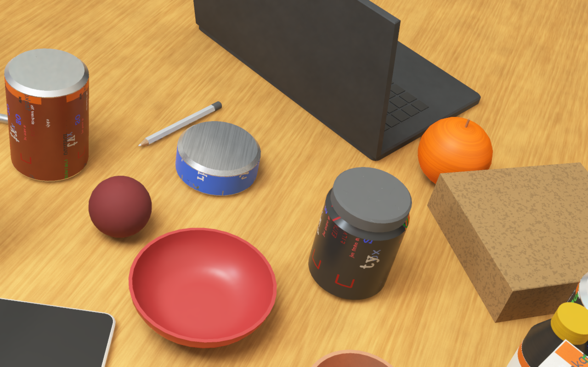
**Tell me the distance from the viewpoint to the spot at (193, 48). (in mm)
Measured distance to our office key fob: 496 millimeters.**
981 millimeters

